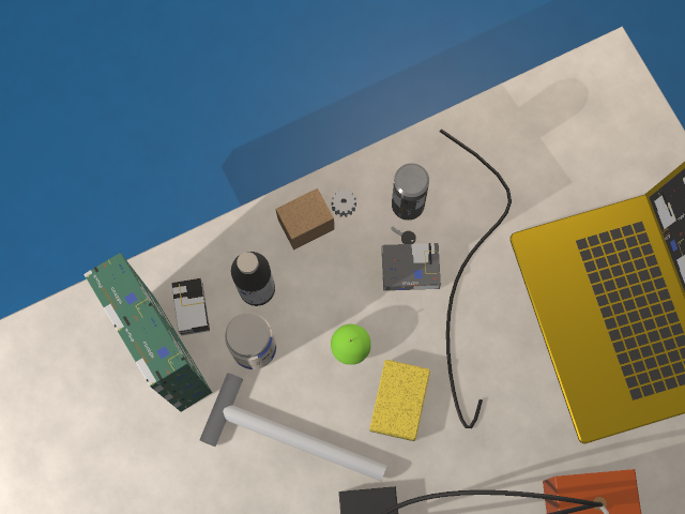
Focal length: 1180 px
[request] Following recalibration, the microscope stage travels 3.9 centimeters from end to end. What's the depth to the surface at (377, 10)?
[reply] 293 centimeters
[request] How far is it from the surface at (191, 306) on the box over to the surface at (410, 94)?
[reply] 122 centimeters
